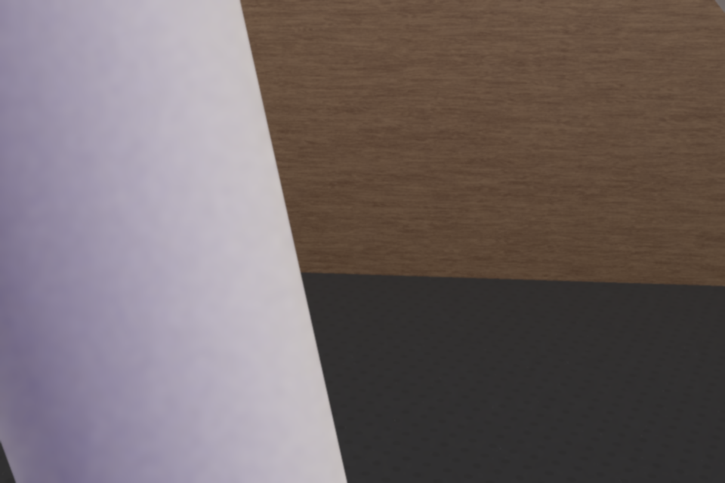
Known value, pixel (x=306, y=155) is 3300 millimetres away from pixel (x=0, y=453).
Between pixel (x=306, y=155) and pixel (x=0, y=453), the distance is 3300 millimetres.
